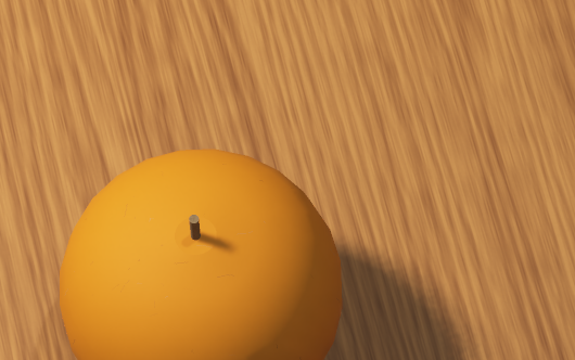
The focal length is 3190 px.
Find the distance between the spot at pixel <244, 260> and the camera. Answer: approximately 32.1in
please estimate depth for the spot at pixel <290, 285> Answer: approximately 32.2in
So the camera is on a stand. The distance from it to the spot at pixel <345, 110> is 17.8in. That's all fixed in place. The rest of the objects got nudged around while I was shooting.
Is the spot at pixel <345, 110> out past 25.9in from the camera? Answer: nope
